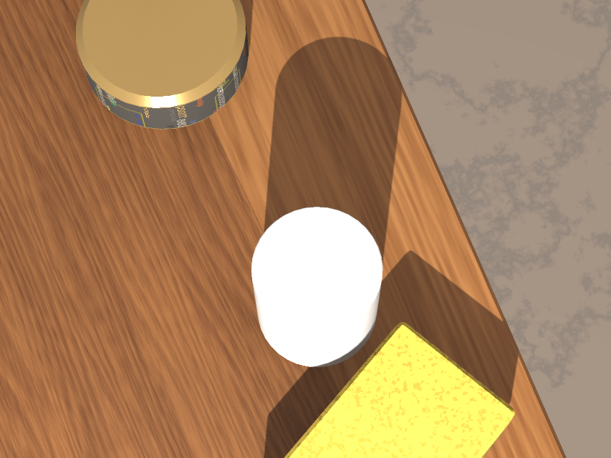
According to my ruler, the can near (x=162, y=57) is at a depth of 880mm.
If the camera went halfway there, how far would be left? That would be 440mm.
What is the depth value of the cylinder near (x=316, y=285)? It's 788mm away.
